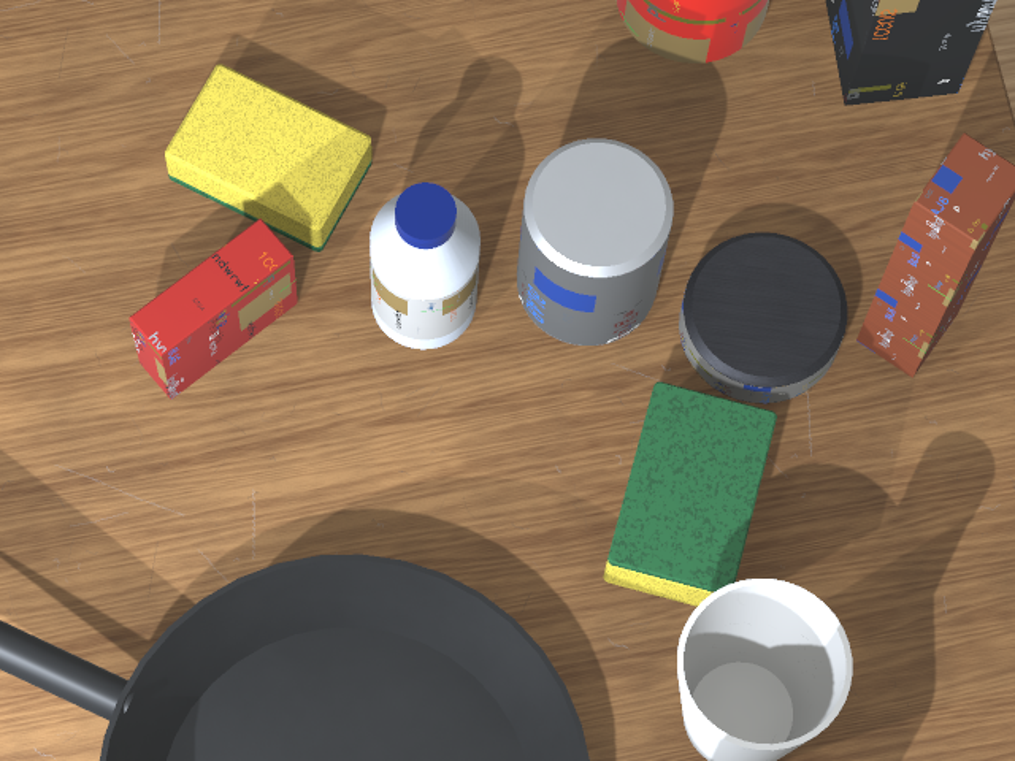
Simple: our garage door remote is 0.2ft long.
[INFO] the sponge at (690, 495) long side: 0.3ft
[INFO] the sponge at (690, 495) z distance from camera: 5.1ft
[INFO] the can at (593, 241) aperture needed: 0.2ft
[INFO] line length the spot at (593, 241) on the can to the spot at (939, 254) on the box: 0.6ft
